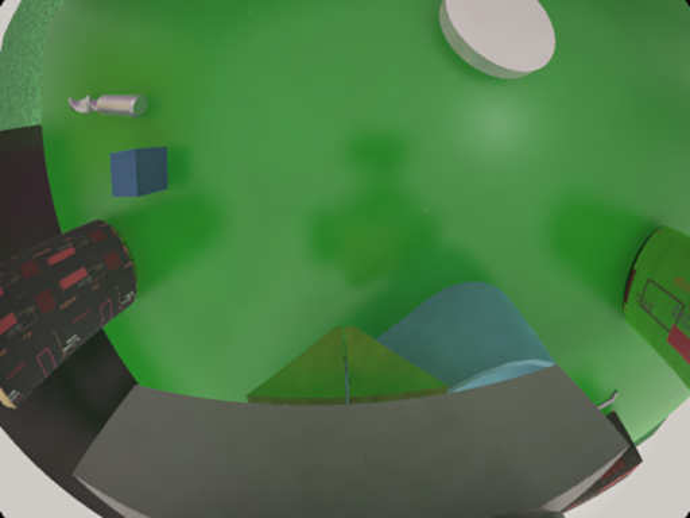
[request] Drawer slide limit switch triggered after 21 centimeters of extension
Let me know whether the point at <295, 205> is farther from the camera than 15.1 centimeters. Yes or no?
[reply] no
